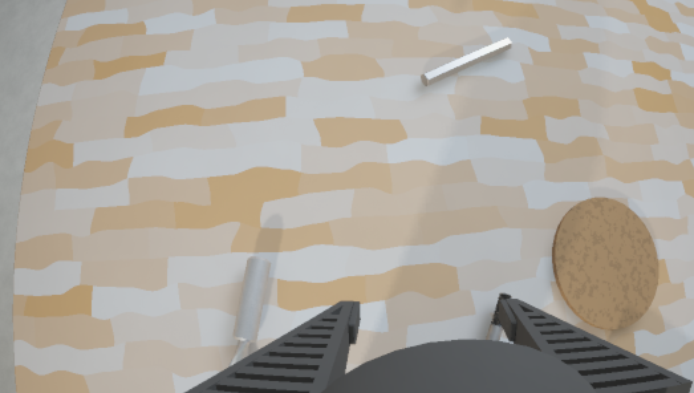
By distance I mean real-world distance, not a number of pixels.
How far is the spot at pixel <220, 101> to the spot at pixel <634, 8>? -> approx. 15in
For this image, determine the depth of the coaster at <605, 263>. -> approx. 10in
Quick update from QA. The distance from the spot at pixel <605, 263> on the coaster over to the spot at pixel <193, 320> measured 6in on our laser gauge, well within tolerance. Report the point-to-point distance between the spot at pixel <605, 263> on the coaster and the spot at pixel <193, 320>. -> 6in
